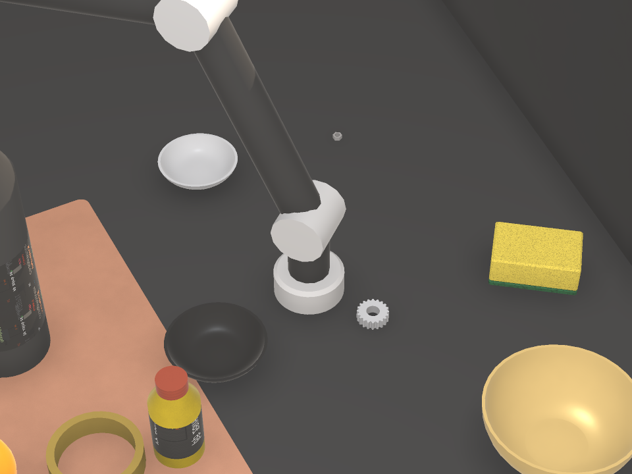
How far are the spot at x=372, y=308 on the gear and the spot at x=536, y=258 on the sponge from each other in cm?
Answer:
18 cm
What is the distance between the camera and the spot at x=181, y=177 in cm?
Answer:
158 cm
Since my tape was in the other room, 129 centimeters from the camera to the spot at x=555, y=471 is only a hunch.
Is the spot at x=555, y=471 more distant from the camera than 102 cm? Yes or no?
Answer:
yes
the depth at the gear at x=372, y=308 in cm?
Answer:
143 cm
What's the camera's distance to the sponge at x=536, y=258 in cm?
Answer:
144 cm
